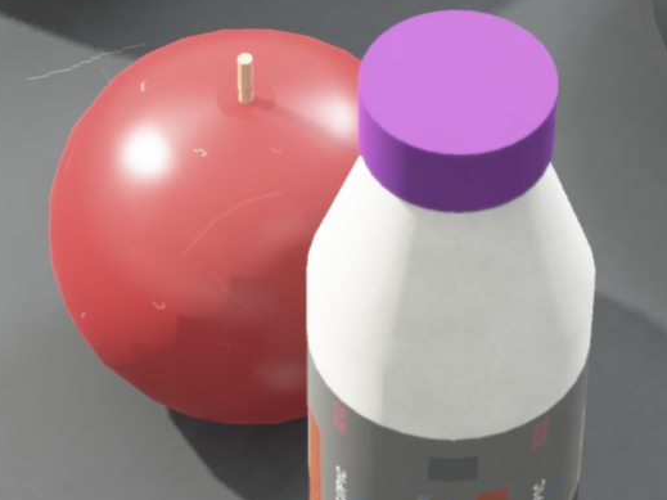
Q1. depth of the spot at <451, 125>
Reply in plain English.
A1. In camera coordinates, the spot at <451, 125> has a depth of 21.2 inches.

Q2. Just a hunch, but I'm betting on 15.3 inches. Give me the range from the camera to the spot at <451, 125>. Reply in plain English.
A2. The spot at <451, 125> has a depth from the camera of 21.2 inches.

